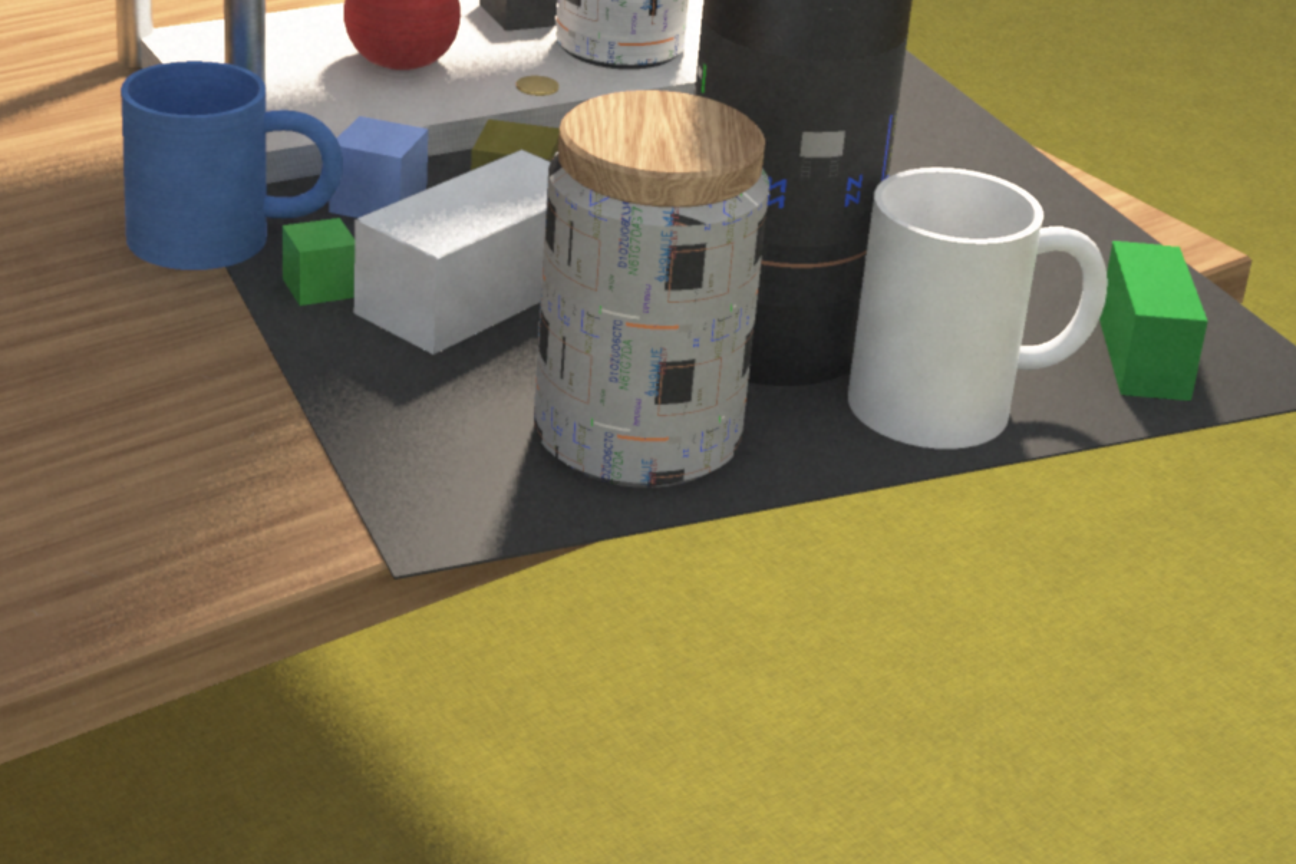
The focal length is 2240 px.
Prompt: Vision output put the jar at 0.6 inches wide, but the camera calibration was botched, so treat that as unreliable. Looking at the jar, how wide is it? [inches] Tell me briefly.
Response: Width-wise, the jar comes in at 3.3 inches.

